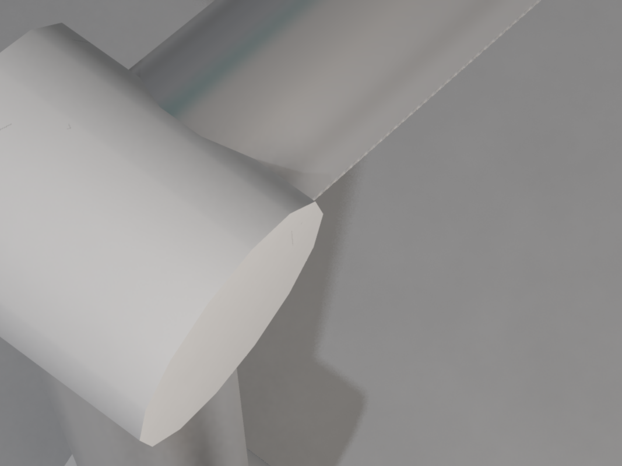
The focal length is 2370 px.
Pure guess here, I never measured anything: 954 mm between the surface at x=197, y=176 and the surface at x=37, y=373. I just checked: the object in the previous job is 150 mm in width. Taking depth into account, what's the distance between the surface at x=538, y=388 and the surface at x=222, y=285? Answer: Somewhere around 706 mm.
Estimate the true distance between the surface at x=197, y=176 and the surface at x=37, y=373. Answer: approx 683 mm
